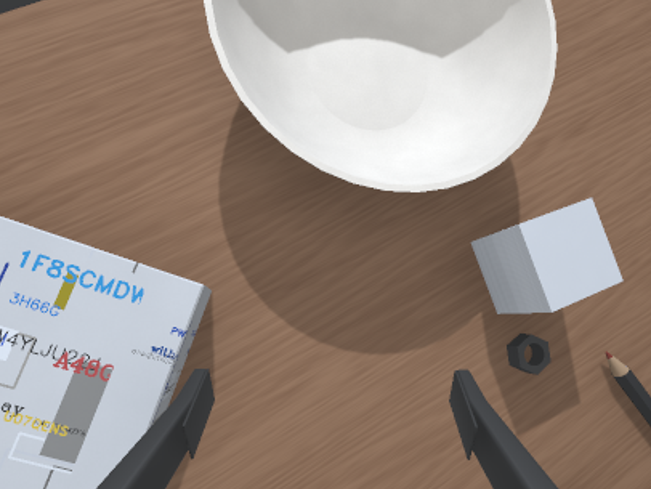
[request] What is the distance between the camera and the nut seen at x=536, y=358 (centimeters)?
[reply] around 21.9 centimetres
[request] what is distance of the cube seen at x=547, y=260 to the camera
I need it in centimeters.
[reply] around 18.7 centimetres
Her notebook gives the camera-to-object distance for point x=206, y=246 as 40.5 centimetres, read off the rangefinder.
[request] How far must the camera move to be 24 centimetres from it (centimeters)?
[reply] 16.5 centimetres
